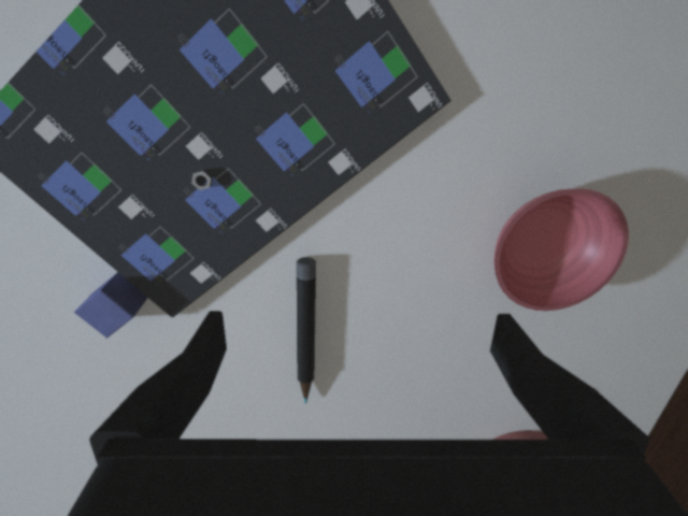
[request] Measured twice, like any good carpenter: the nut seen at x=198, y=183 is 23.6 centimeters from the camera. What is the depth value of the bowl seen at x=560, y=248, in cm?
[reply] 27.4 centimeters.
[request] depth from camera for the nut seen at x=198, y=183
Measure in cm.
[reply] 23.6 centimeters.
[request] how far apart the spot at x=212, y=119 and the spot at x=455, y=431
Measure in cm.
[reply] 29.5 centimeters.
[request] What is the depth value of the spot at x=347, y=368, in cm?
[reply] 31.2 centimeters.
